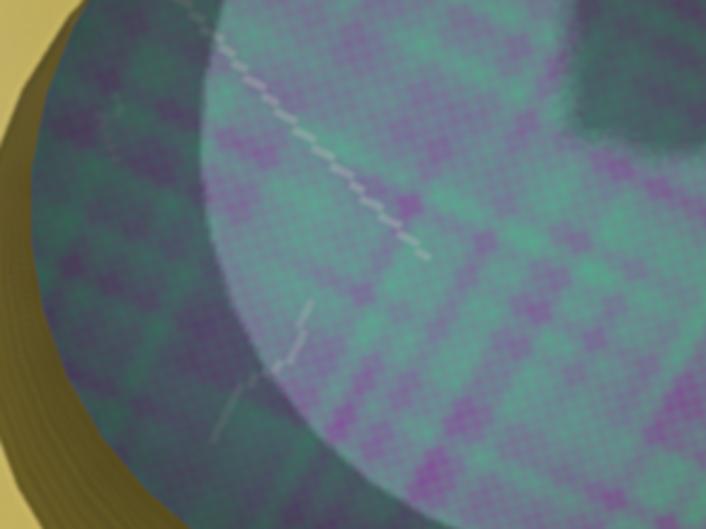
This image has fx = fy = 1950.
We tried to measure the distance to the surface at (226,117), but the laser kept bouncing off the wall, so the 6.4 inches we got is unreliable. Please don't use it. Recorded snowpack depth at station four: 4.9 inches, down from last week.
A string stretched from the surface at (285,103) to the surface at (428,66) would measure 0.5 inches.
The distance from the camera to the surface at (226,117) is 6.7 inches.
